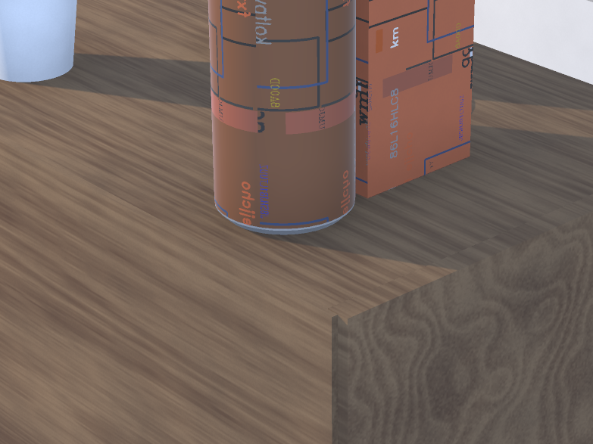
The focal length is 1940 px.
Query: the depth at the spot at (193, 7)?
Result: 1164 mm
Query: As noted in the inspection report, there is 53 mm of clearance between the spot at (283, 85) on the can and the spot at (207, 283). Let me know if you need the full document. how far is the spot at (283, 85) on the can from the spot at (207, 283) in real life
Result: 53 mm
